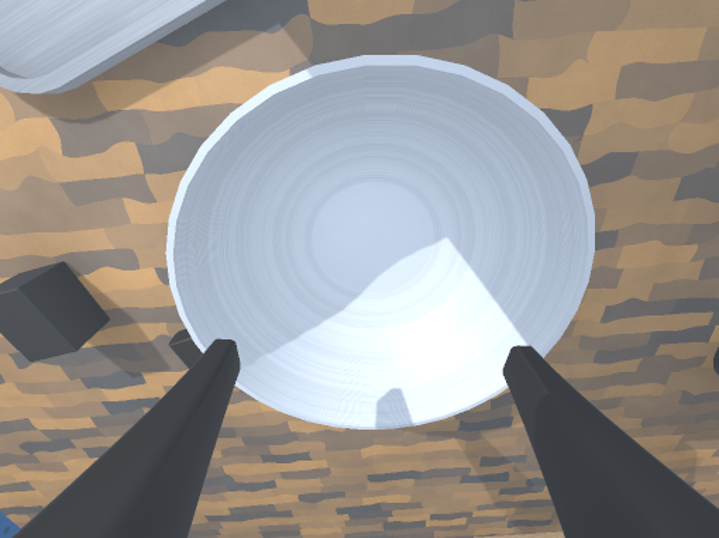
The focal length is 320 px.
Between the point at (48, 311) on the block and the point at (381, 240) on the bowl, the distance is 21.5 centimetres.
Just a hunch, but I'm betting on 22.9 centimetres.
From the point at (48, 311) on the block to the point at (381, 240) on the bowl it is 21.5 centimetres.
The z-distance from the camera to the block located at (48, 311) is 20.2 centimetres.
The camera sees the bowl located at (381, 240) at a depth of 21.4 centimetres.
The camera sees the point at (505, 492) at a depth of 37.5 centimetres.
